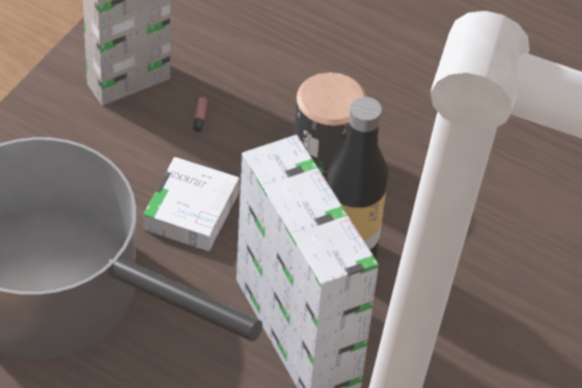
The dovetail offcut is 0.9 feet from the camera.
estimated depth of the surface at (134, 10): 6.6 feet
